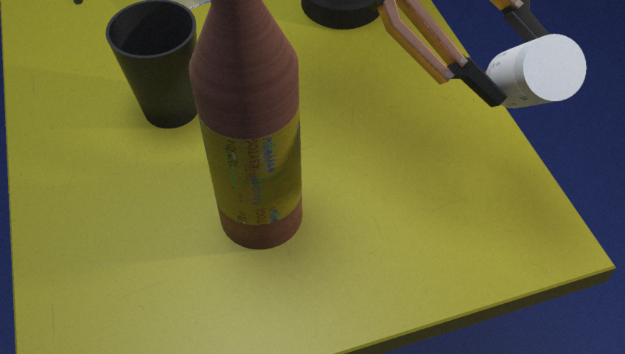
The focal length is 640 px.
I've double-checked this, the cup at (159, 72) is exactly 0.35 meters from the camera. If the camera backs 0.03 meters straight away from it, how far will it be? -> 0.38 meters.
